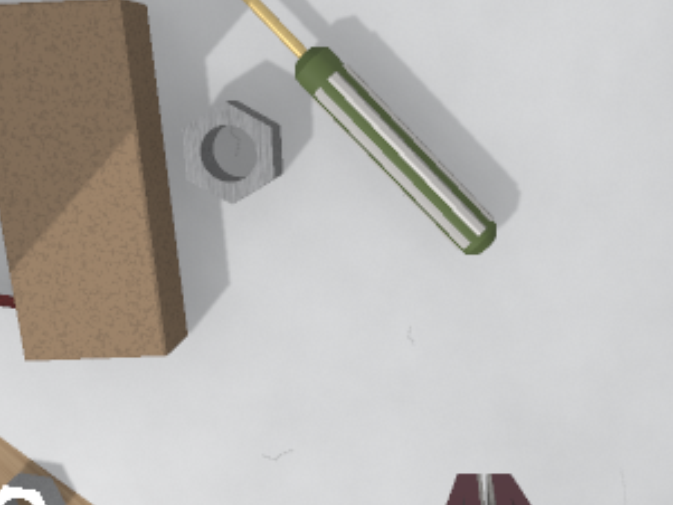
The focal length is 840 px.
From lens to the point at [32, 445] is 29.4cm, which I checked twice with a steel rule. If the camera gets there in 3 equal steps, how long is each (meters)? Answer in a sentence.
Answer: It works out to 0.098 meters.
